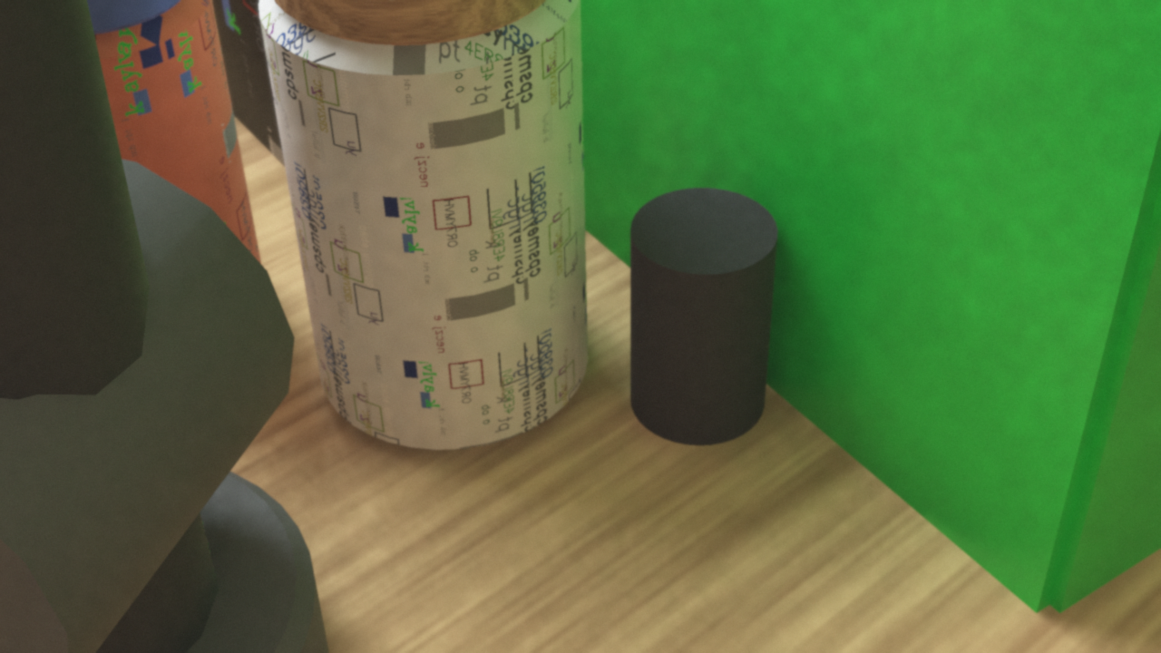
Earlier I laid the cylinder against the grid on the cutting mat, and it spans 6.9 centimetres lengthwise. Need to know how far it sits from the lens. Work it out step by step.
Physical size = 6.9 cm (your figure)
Opposite edges: (703, 188), (703, 444)
Size in pixels = 444 − 188 = 256 px
Focal length ≈ 1560 px
Distance from the camera = focal length × physical size / size in pixels = 1560 × 6.9 / 256 = 42.0 cm
